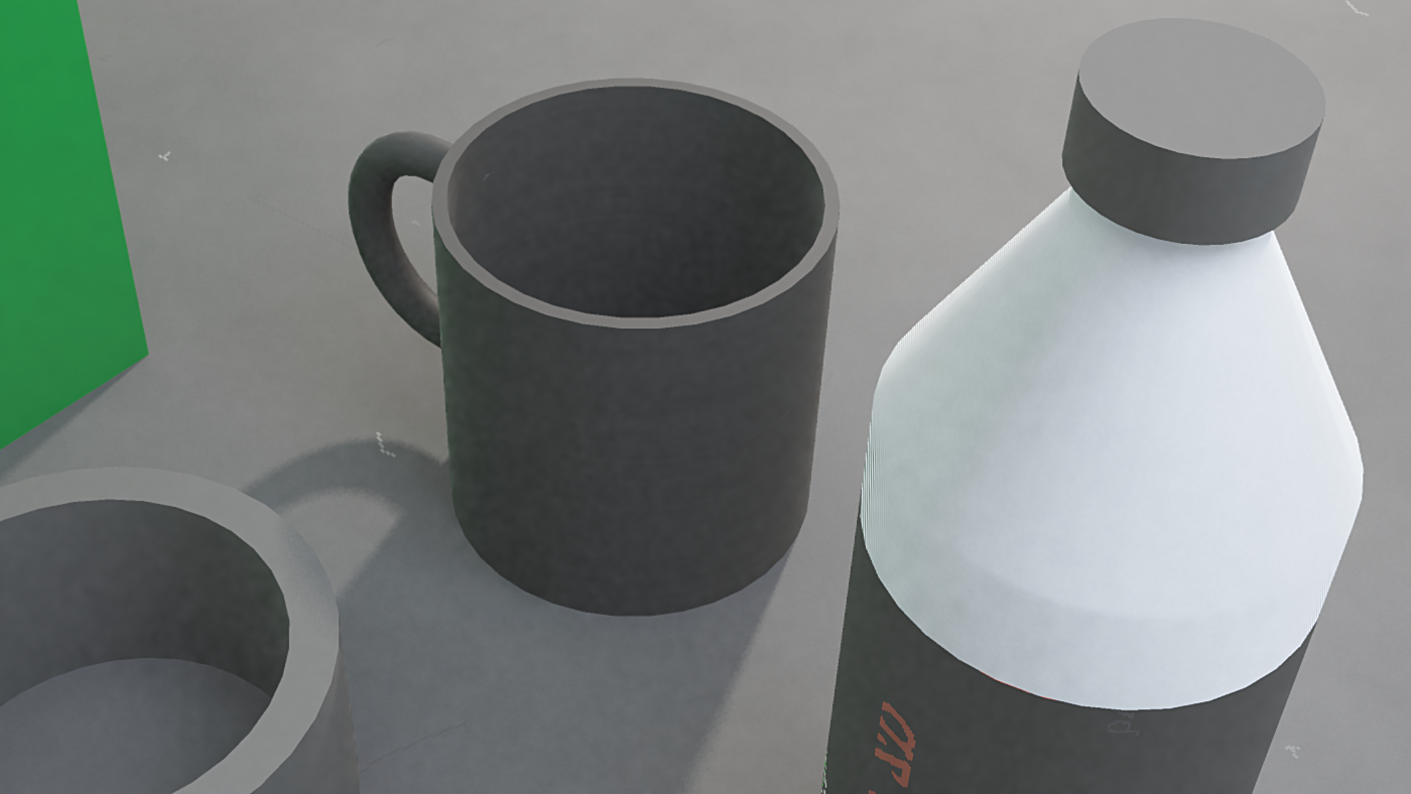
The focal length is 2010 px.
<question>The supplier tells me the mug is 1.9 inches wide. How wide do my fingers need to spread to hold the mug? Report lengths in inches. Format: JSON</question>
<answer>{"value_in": 1.9}</answer>
